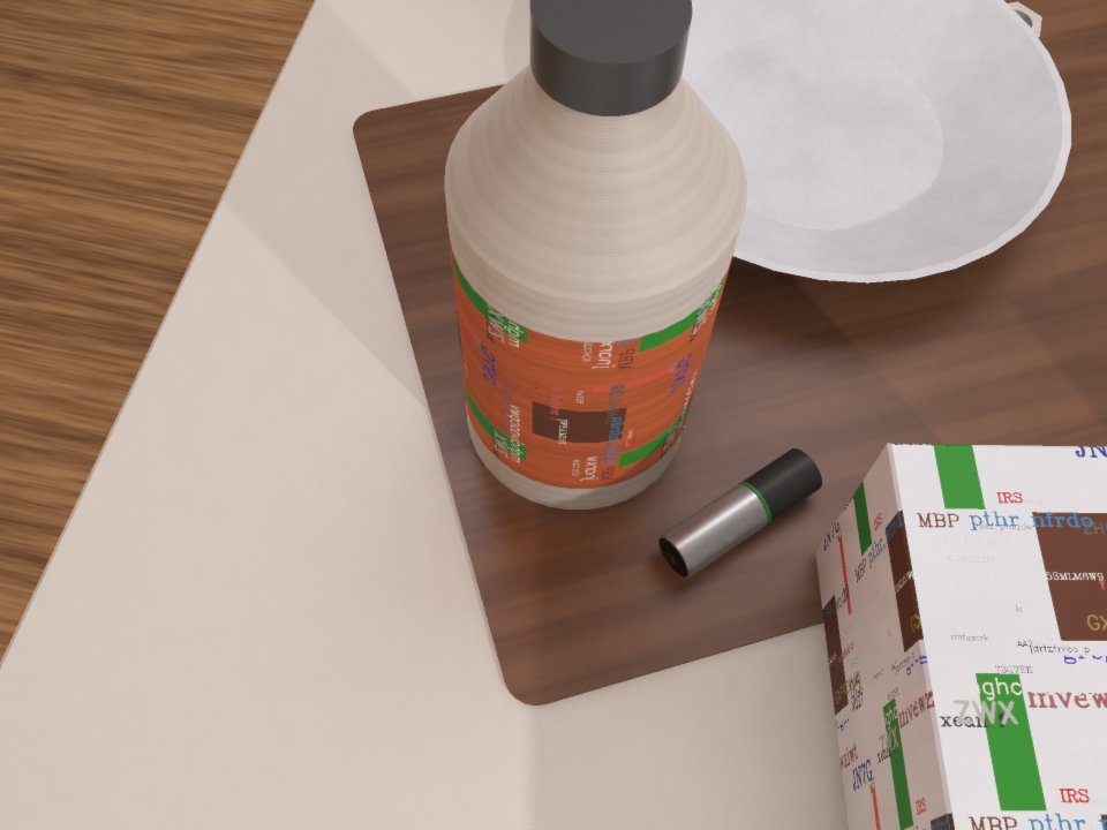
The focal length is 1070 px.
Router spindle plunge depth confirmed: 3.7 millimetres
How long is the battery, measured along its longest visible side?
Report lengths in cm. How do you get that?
Distance from the camera ≈ 30.6 cm
Edges: (668, 560), (814, 463)
Apparent size = √((814 − 668)² + (560 − 463)²) = 175 px
Actual size = distance from the camera × apparent size / focal length = 30.6 × 175 / 1070 = 5.0 cm
